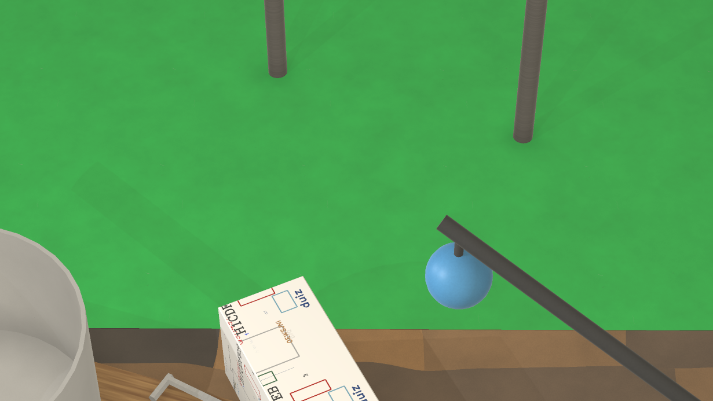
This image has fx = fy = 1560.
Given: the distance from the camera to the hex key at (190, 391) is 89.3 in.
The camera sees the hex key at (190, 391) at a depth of 89.3 in.
